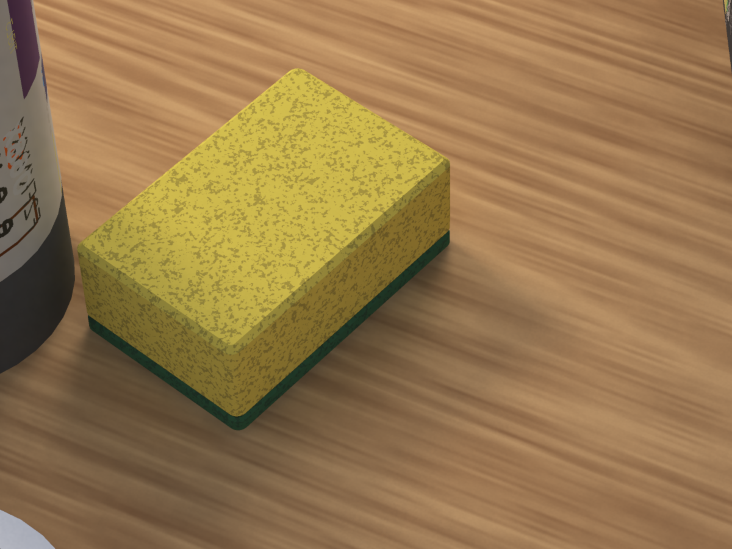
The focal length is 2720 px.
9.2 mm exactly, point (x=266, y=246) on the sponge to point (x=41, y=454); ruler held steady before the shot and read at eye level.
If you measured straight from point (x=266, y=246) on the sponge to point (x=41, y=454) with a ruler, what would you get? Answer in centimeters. Roughly 9.2 centimeters. The 9.2 mm figure must have the wrong number or unit.
